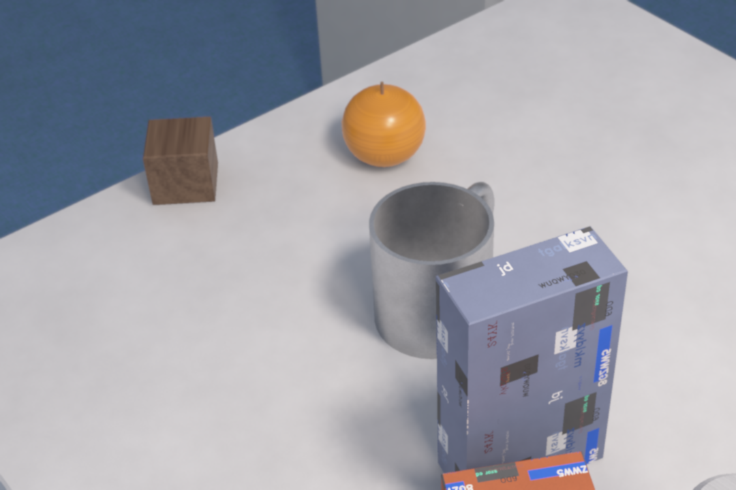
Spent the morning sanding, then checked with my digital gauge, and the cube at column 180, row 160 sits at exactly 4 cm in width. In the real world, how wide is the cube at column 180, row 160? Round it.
4 cm
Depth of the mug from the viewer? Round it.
roughly 63 cm
